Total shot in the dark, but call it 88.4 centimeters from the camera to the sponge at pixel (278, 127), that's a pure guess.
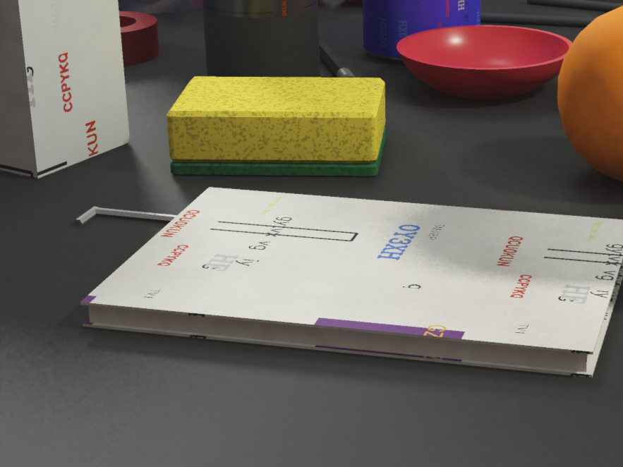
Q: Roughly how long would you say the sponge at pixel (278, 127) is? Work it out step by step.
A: Depth ≈ 64.9 cm
Opposite edges: (167, 126), (384, 126)
Apparent span = 384 − 167 = 217 px
Focal length ≈ 1500 px
Actual span = depth × apparent span ÷ focal length = 64.9 × 217 ÷ 1500 = 9.4 cm
